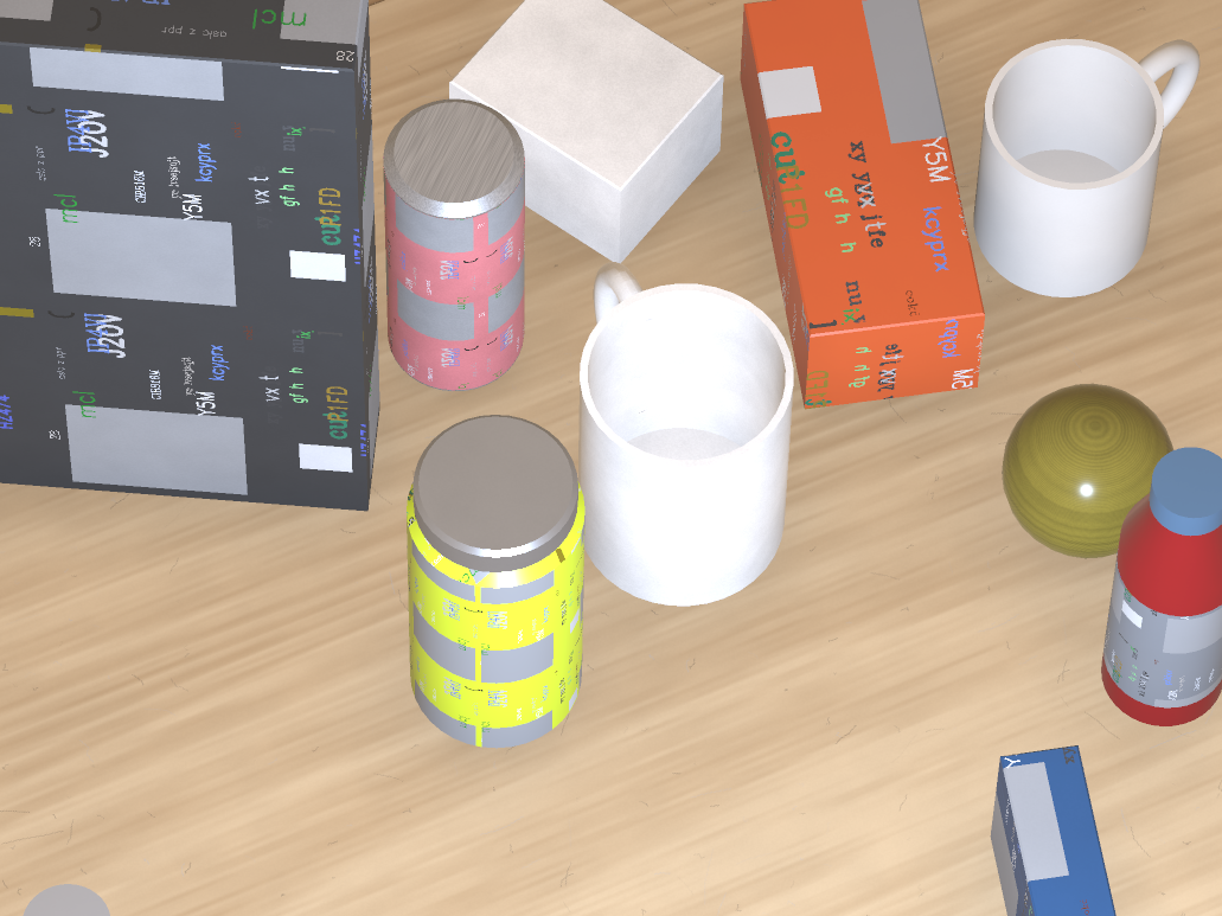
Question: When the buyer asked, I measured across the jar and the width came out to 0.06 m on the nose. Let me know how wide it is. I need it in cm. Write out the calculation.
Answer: Real size = 6.0 cm (as stated)
Answer: 6.0 cm
